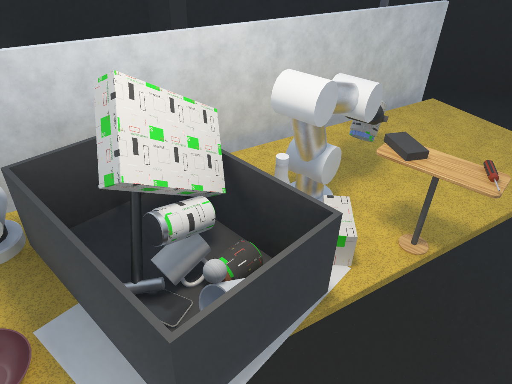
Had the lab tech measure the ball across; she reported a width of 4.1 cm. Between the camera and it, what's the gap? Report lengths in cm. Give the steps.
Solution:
True size = 4.1 cm (from the question)
Edges: (202, 271), (226, 271)
Apparent size = 226 - 202 = 24 px
Focal length: about 410 px
Distance = focal length * true size / apparent size = 410 * 4.1 / 24 = 70.0 cm
